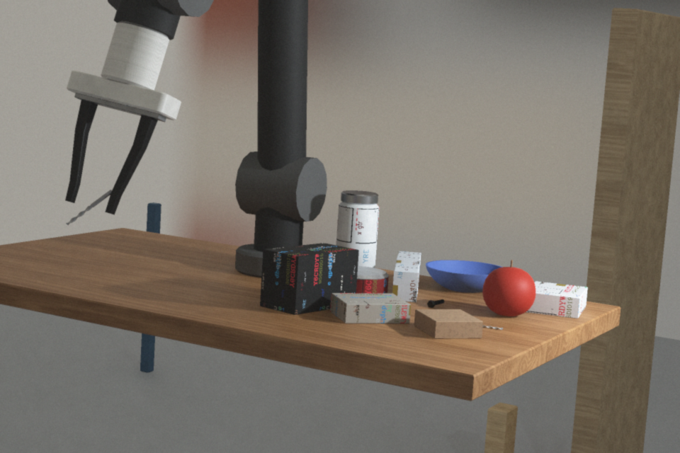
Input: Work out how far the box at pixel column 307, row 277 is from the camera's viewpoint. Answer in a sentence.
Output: The distance between the lens and the box at pixel column 307, row 277 is 5.6 ft.
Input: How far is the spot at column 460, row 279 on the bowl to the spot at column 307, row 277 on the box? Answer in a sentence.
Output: From the spot at column 460, row 279 on the bowl to the spot at column 307, row 277 on the box it is 1 ft.
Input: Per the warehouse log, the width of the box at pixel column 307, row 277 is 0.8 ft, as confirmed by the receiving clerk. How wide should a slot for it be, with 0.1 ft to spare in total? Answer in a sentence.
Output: It works out to 0.9 ft.
